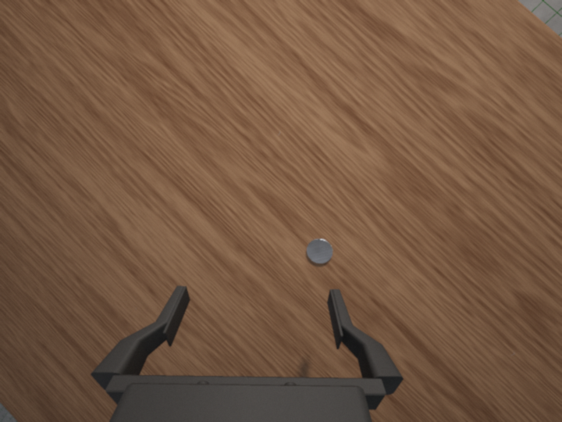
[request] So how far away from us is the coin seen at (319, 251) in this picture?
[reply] 17.6 centimeters
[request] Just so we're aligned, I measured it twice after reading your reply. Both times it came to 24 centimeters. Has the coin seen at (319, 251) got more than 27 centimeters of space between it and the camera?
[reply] no
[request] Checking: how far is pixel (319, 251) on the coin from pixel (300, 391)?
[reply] 14.1 centimeters
